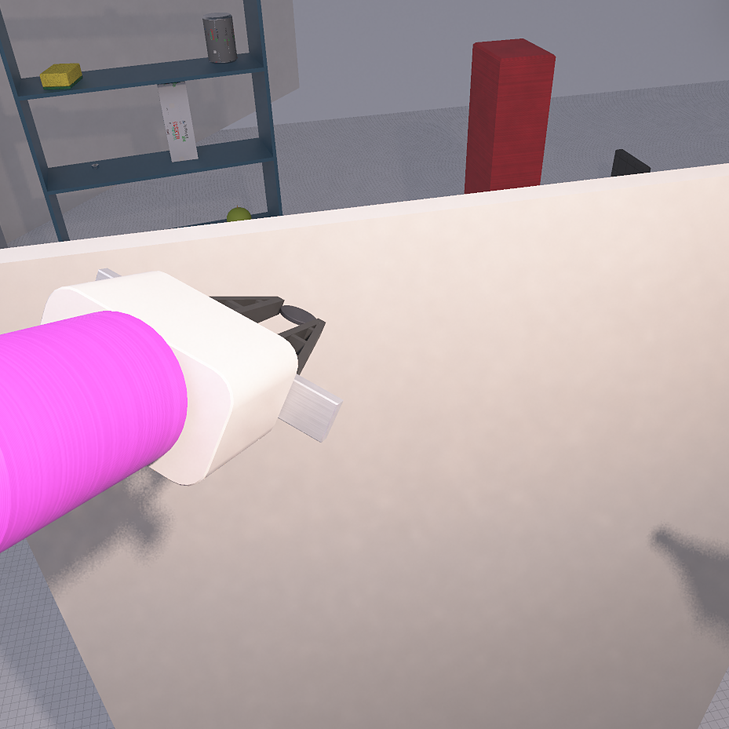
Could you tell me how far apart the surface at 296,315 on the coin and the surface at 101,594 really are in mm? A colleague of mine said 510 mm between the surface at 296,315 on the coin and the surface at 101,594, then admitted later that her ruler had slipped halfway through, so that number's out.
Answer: approx 393 mm
